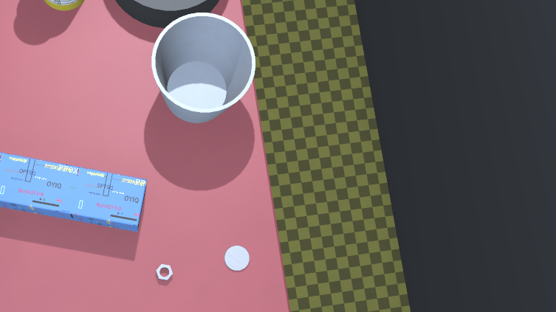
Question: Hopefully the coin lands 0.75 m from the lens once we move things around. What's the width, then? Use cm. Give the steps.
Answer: Depth ≈ 88.7 cm
Endpoints: (224, 258), (249, 258)
Span in pixels = 249 - 224 = 25 px
Focal length ≈ 1010 px
True span = depth * span in pixels / focal length = 88.7 * 25 / 1010 = 2.2 cm
